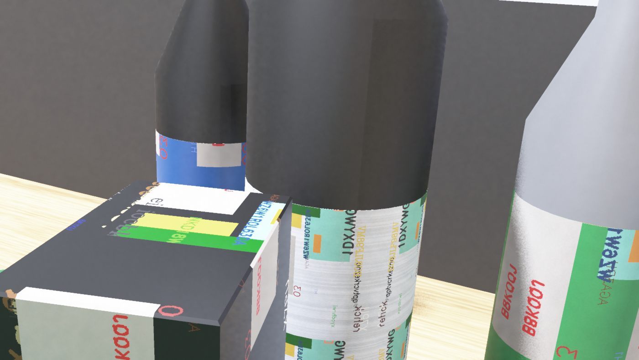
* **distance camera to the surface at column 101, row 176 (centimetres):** 65.7
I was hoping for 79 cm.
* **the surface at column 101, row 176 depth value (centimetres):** 65.7
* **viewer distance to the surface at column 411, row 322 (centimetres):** 45.3
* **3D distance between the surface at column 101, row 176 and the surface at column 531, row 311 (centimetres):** 51.8
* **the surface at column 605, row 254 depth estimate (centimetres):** 25.8
